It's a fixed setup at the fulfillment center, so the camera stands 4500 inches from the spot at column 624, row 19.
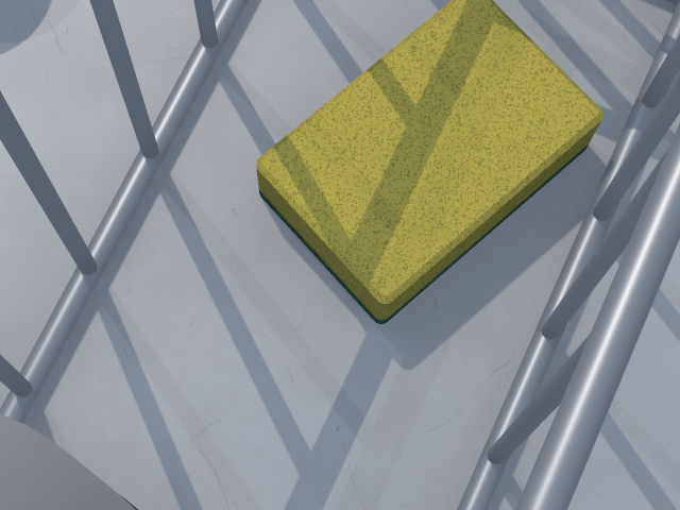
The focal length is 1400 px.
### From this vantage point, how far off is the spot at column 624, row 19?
About 20.6 inches, going by the photo. Is 4500 inches a typo?

